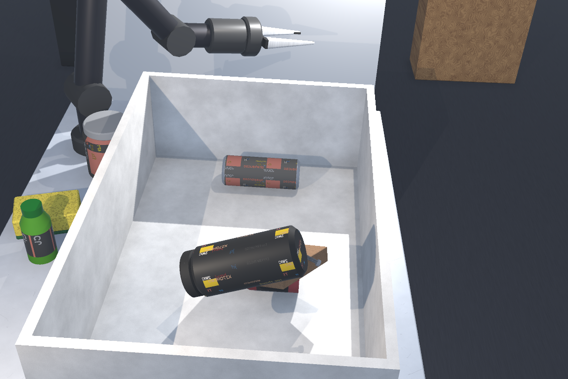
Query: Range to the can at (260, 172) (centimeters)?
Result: 118.3 cm from the camera.
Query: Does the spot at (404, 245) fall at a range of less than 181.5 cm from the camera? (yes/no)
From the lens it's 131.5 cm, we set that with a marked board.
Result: Yes.
